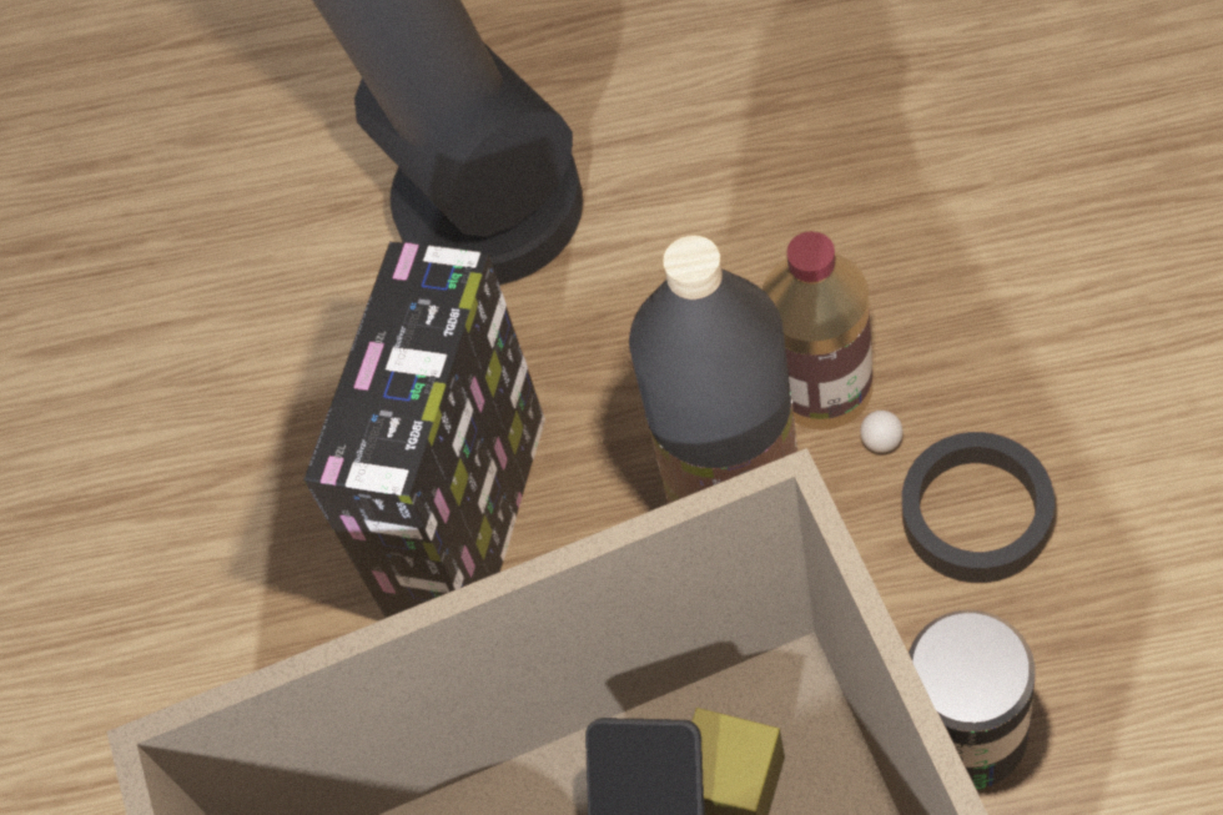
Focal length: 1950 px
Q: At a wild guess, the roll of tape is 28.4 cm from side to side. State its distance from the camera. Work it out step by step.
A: True span: about 9.6 cm
Opposite edges: (903, 502), (1052, 512)
Span in pixels = sqrt((1052 - 903)^2 + (512 - 502)^2) = 149 px
Depth = focal length * true span / span in pixels = 1950 * 9.6 / 149 = 125.6 cm
